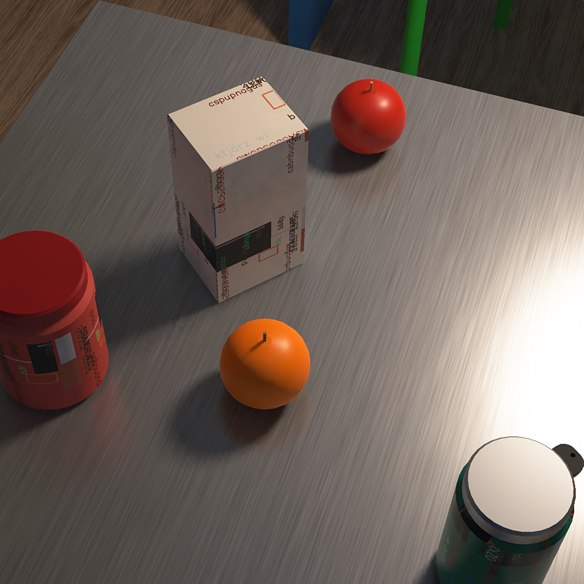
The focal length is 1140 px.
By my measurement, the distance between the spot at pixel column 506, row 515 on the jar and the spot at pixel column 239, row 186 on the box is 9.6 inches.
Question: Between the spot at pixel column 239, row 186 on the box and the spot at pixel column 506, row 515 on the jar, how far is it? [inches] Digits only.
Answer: 9.6

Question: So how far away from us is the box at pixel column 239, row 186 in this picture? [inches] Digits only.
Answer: 25.7

